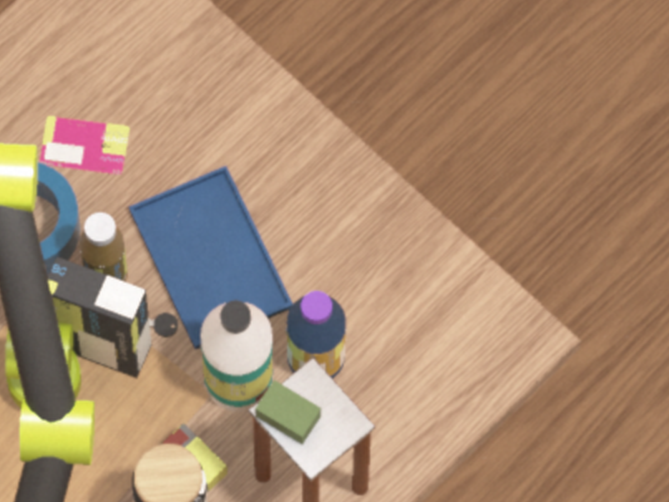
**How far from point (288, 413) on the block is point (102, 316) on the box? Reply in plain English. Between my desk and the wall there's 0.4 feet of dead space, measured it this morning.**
approx 0.8 feet

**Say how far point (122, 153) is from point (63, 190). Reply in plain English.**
0.3 feet or so.

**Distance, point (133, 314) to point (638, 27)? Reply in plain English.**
That's roughly 4.6 feet.

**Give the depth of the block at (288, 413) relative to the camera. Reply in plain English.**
Roughly 13.5 feet from the viewpoint.

